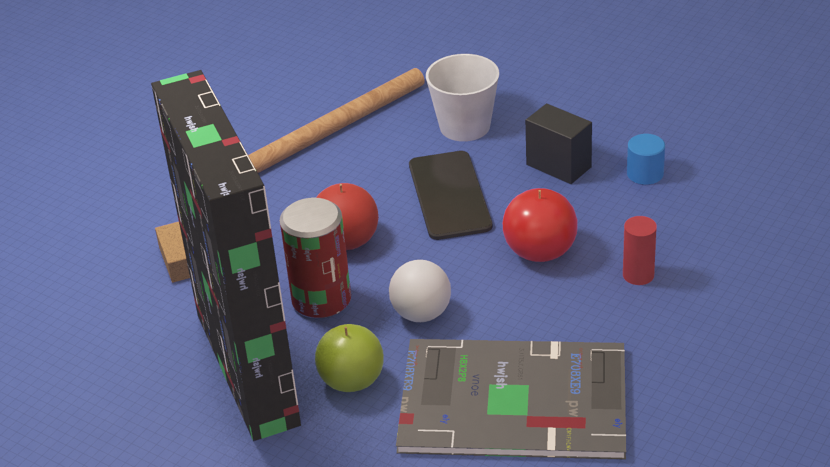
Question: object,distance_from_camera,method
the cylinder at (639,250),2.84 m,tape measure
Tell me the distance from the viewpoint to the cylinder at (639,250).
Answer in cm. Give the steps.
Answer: Depth = 284.0 cm (from the question)
So the depth is 284.0 cm.
